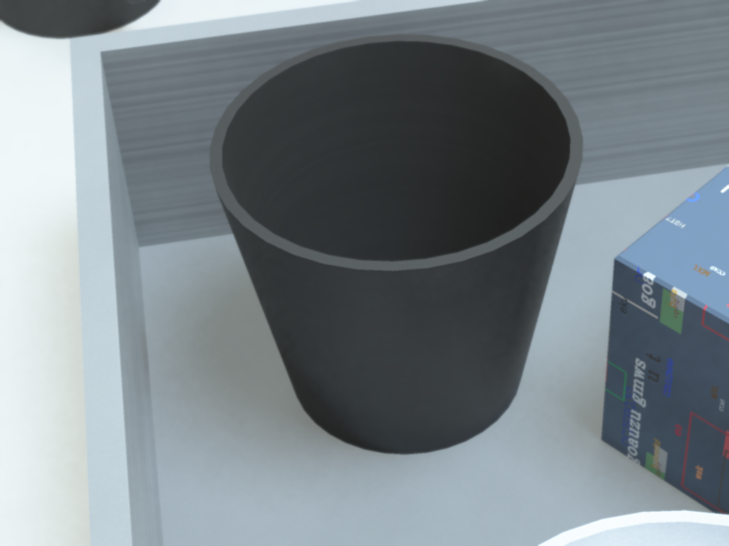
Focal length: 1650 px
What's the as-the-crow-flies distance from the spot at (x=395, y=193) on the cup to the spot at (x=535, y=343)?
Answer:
57 mm
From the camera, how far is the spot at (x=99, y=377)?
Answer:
357 mm
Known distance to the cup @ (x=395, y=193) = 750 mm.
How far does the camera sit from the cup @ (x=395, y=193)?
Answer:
750 mm
